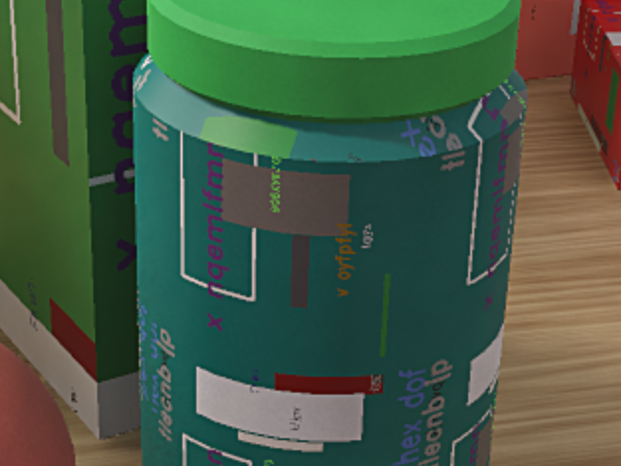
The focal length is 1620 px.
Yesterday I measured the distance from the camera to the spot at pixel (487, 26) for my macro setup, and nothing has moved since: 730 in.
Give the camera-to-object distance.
Roughly 11.4 in. The 730 in figure must have the wrong number or unit.
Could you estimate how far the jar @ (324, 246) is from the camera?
11.4 in
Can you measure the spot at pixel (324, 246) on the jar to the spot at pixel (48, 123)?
3.7 in
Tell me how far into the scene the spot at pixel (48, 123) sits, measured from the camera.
14.1 in
